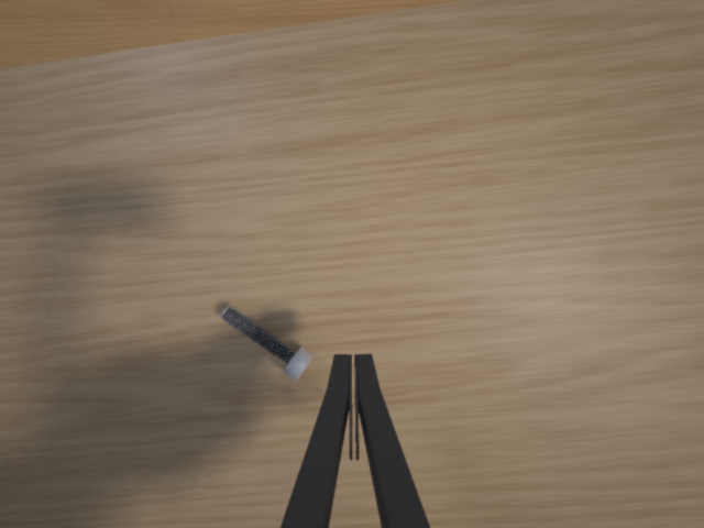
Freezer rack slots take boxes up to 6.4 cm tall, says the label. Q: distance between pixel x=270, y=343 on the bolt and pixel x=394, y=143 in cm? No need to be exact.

14 cm.

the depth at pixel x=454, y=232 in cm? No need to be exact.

18 cm.

